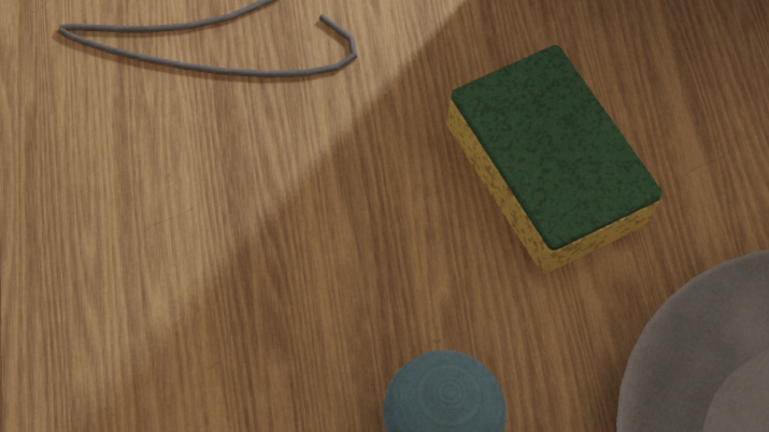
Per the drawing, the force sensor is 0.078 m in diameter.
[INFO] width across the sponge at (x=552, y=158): 0.071 m
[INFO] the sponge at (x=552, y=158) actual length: 0.104 m
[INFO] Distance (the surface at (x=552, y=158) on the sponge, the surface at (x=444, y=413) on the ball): 0.154 m
